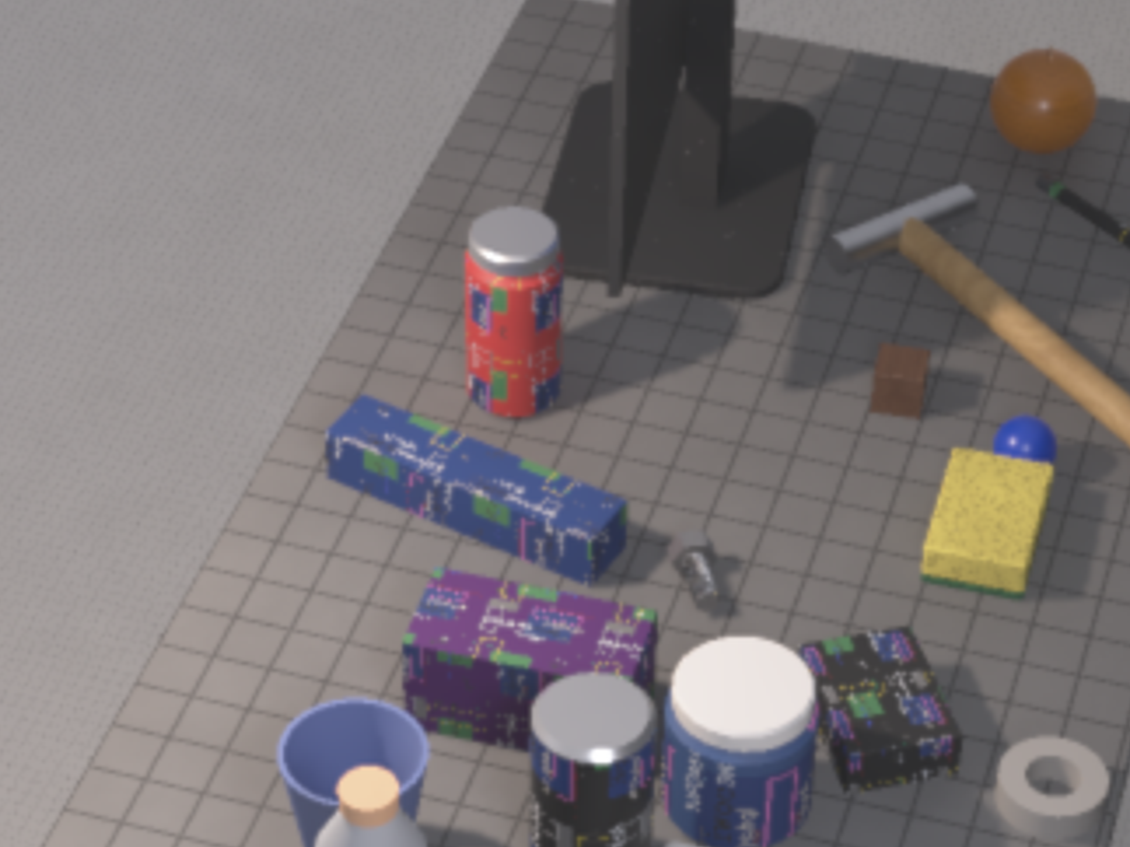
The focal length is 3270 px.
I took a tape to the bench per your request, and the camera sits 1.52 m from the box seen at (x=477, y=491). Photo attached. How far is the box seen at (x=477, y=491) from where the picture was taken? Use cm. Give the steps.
Depth = 152.0 cm (your figure)
There's nothing to calculate: the depth is 152.0 cm.
